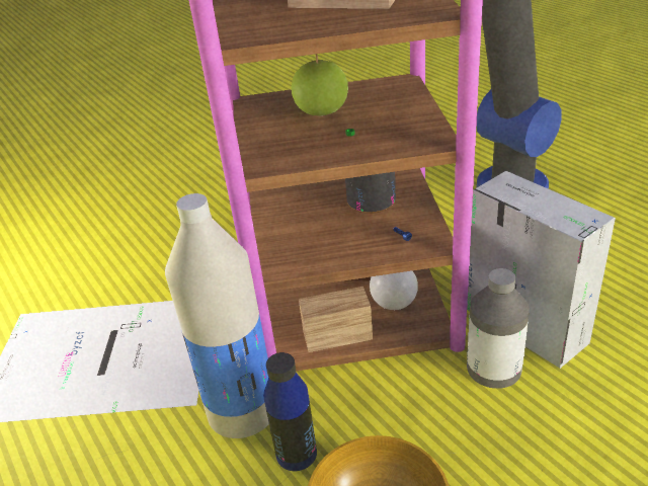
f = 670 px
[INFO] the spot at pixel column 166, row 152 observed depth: 142.4 centimetres
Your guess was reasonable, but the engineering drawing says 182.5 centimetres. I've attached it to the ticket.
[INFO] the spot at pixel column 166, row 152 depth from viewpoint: 182.5 centimetres
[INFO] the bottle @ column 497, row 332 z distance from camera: 100.3 centimetres
